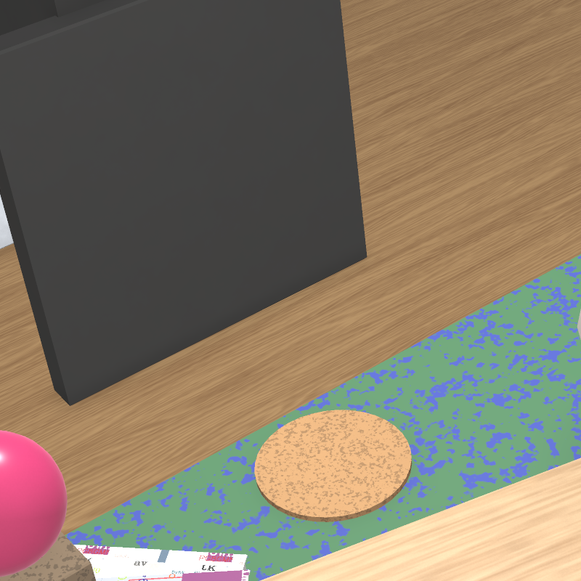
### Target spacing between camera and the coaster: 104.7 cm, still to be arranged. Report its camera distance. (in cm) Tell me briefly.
That's 89.8 cm.

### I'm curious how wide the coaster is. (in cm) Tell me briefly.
Probably around 10 cm.

